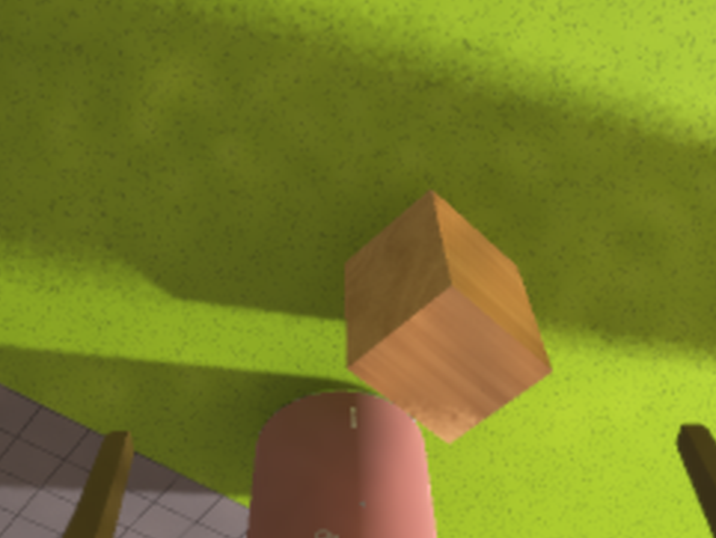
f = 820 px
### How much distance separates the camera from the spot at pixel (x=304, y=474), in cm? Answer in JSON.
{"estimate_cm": 22.1}

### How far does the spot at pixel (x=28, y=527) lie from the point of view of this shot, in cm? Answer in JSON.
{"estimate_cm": 28.3}

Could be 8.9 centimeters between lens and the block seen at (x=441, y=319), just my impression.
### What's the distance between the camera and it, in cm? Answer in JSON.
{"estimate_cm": 18.2}

